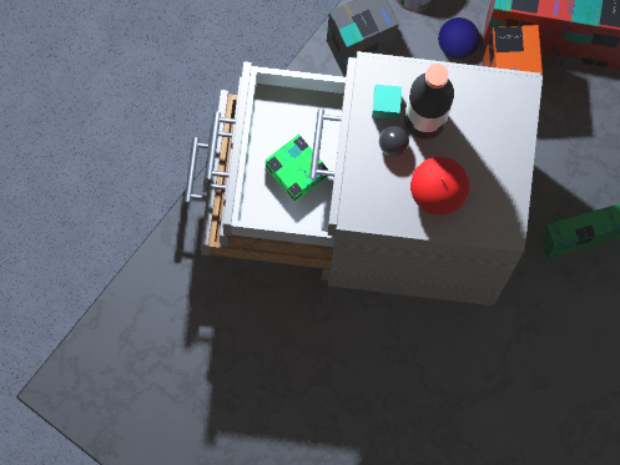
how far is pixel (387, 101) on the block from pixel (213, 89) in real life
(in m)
1.47 m
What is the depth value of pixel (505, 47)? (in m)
3.61 m
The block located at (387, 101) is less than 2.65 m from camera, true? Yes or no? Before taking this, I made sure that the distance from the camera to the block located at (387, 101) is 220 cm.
Yes
